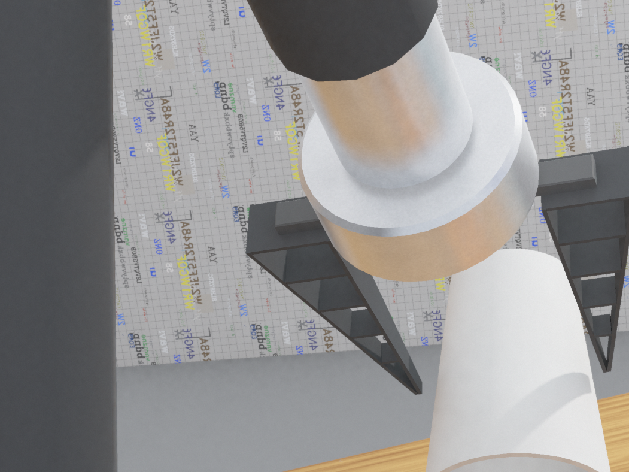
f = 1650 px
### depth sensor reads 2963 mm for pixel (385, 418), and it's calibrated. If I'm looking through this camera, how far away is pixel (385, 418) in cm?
296.3 cm.

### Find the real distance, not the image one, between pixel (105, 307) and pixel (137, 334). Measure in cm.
292.3 cm.

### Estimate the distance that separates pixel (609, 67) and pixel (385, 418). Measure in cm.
75.7 cm.

